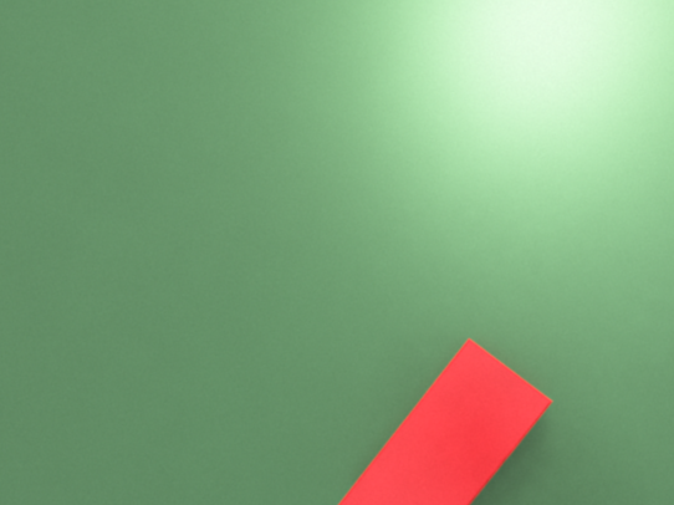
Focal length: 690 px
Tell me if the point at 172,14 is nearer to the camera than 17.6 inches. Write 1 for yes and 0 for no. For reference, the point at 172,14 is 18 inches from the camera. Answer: 0
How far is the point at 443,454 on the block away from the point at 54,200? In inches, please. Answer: 11.8
